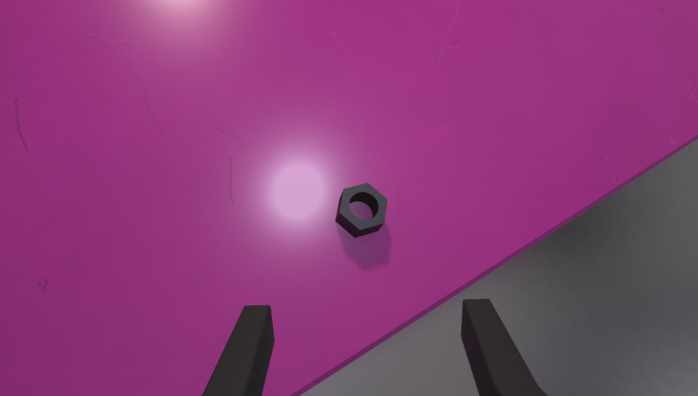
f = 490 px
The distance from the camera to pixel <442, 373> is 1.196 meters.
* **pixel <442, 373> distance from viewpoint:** 1.196 meters.
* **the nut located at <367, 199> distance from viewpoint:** 0.283 meters.
